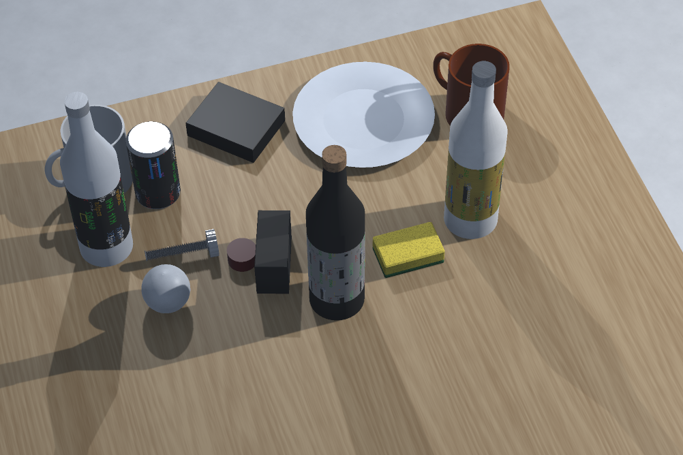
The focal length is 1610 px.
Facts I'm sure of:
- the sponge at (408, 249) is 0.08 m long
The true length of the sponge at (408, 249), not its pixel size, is 0.08 m.
